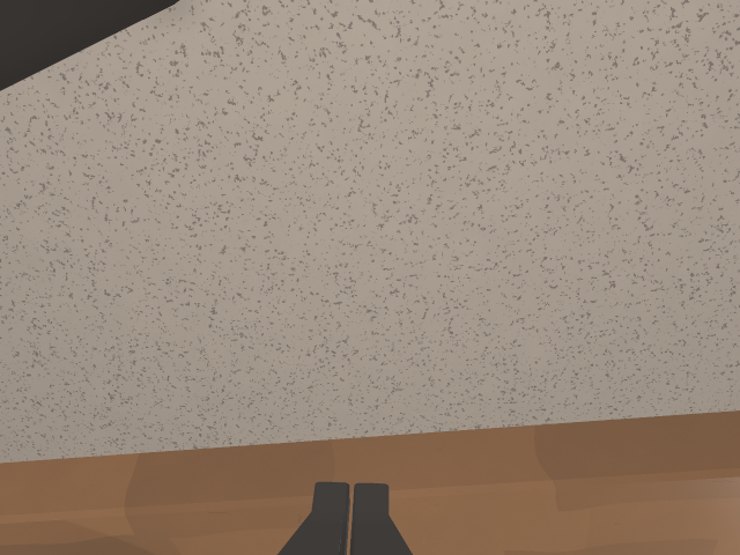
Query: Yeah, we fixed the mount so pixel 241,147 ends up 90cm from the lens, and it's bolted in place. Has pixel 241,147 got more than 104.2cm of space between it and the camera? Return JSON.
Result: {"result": false}
